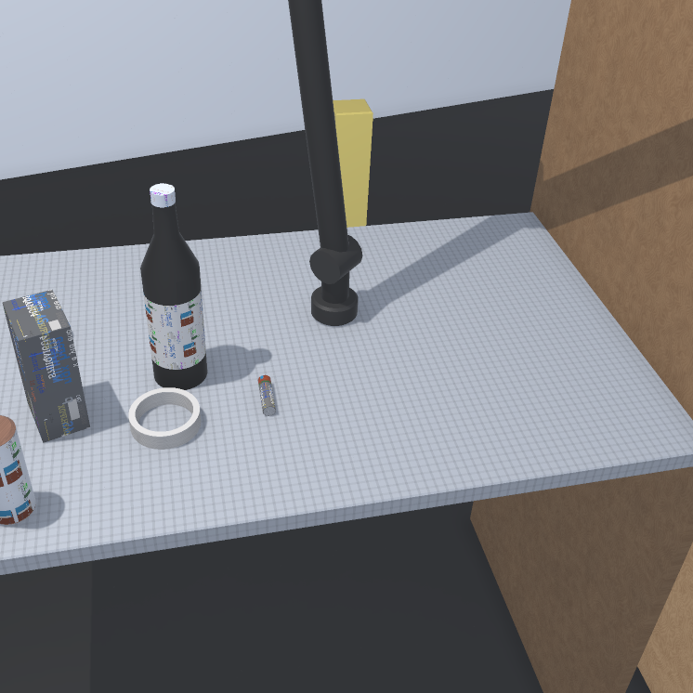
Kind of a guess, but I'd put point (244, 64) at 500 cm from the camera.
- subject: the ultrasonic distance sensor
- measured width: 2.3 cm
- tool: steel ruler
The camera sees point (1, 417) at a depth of 96.1 cm.
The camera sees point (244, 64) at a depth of 365.3 cm.
